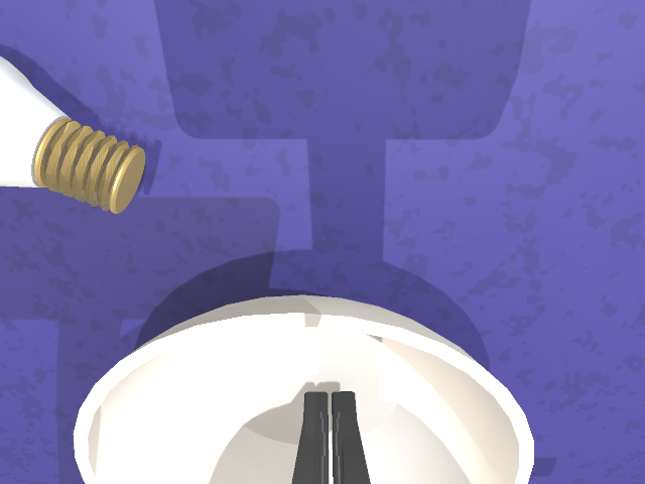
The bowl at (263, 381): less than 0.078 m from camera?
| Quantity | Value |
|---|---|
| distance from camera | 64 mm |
Yes
